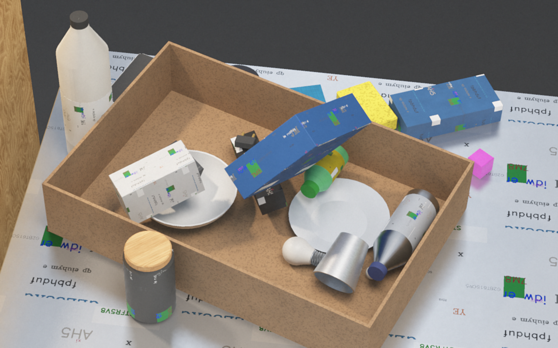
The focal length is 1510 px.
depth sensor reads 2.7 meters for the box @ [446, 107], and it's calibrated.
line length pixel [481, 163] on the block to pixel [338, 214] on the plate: 0.27 meters
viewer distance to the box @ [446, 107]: 2.7 meters
